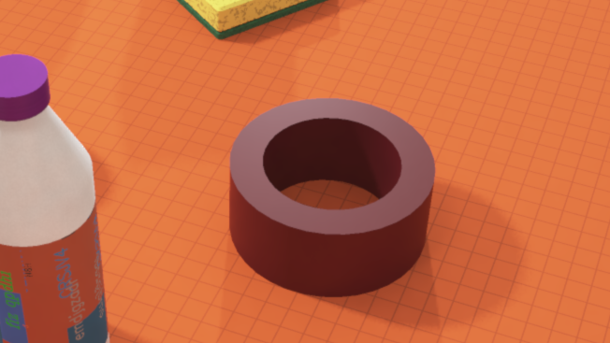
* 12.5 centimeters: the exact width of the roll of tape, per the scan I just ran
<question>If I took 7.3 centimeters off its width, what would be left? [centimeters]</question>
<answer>5.2 centimeters</answer>
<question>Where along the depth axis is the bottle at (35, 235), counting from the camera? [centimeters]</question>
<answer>roughly 65 centimeters</answer>
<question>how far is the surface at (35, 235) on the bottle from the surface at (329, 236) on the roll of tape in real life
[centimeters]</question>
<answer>roughly 19.6 centimeters</answer>
